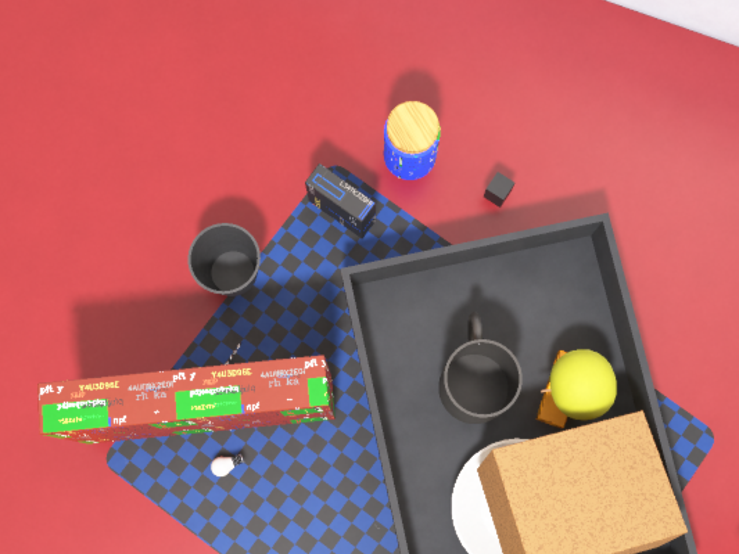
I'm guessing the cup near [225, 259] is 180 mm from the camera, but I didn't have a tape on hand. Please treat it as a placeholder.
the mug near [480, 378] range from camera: 1307 mm
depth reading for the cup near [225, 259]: 1337 mm
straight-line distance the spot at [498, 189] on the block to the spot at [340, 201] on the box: 187 mm
